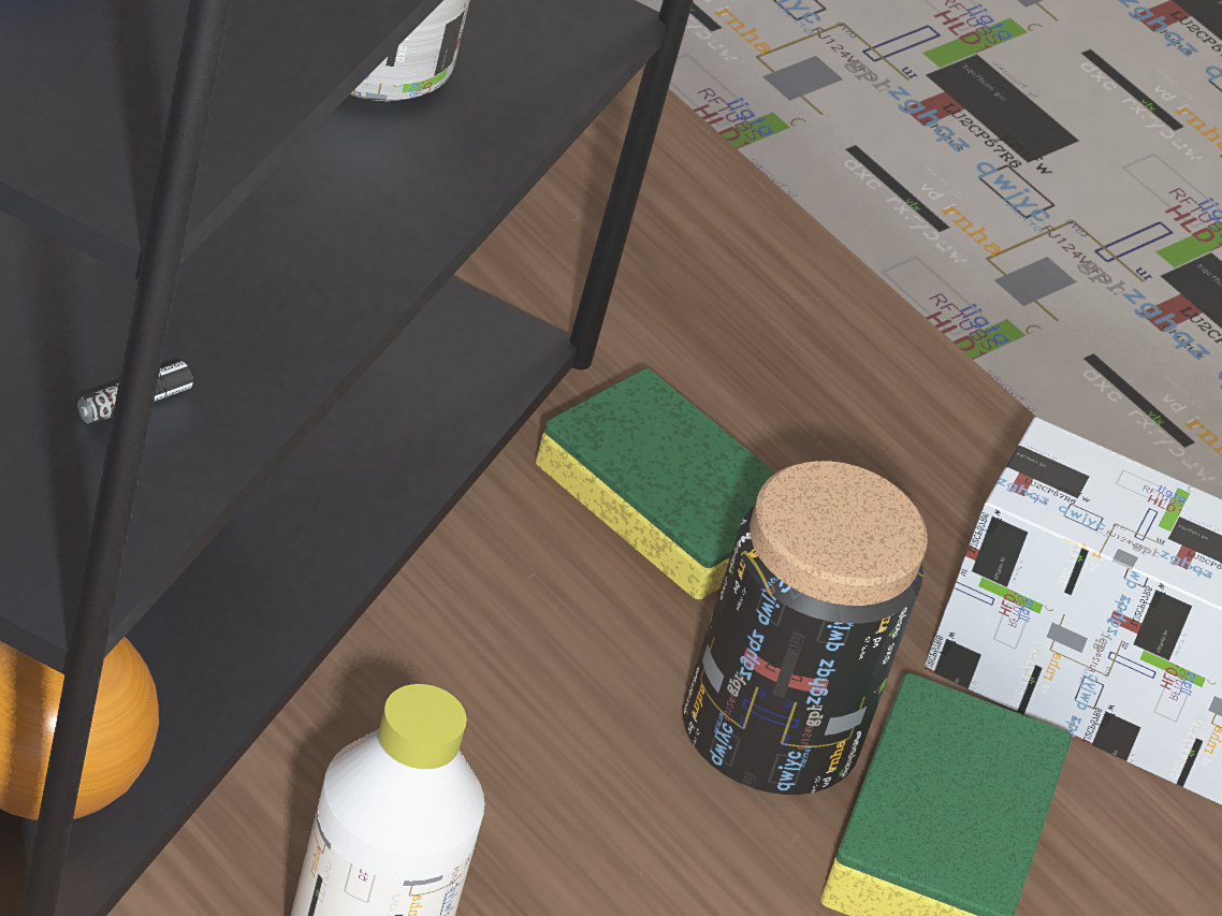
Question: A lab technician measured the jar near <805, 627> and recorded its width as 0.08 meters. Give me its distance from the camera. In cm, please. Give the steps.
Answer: Physical span = 8.0 cm (your figure)
Edges: (717, 598), (894, 657)
Span in pixels = √((894 - 717)² + (657 - 598)²) = 187 px
Focal length ≈ 4520 px
Depth = focal length · physical span / span in pixels = 4520 · 8.0 / 187 = 193.4 cm
